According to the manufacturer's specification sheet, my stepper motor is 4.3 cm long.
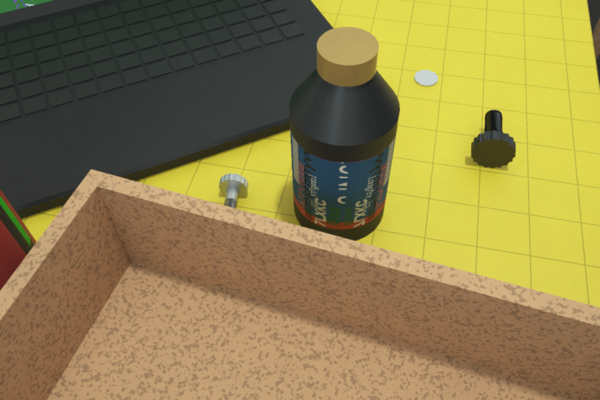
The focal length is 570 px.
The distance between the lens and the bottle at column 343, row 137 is 28.8 cm.
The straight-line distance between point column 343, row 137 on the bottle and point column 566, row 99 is 23.8 cm.
